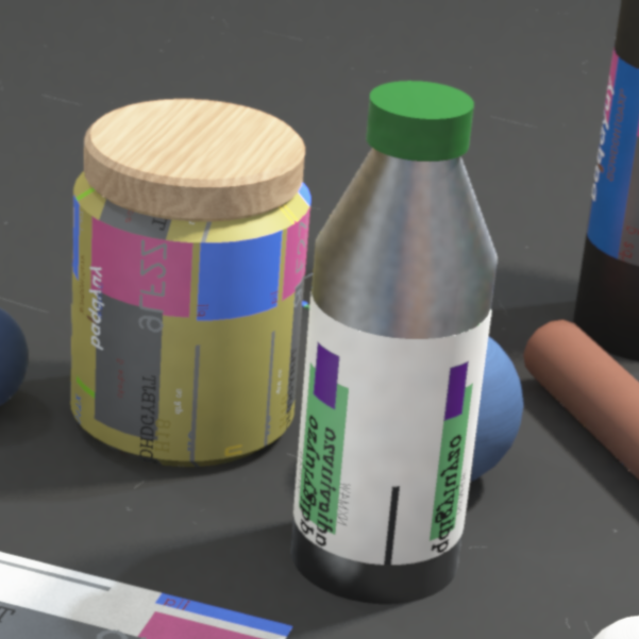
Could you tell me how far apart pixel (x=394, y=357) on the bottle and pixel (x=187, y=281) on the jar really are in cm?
9.5 cm

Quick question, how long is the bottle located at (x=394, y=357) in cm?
16.3 cm

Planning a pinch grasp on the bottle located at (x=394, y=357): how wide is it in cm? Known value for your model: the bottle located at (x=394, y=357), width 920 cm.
That 920 cm doesn't fit this picture. I'd estimate 5.3 cm.

